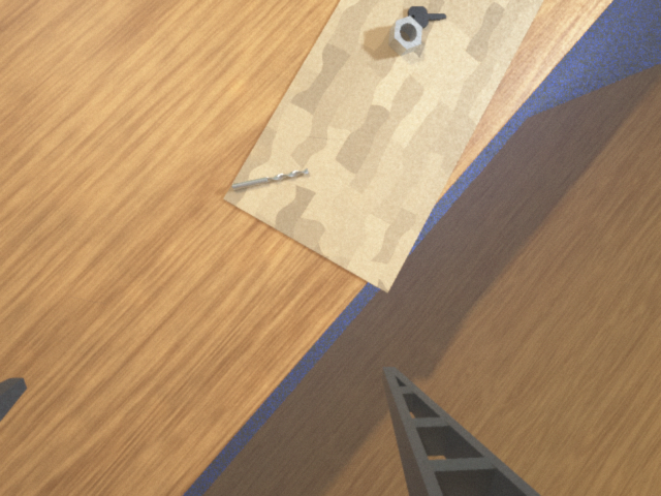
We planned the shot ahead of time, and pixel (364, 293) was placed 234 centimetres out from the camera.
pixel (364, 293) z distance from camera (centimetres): 234
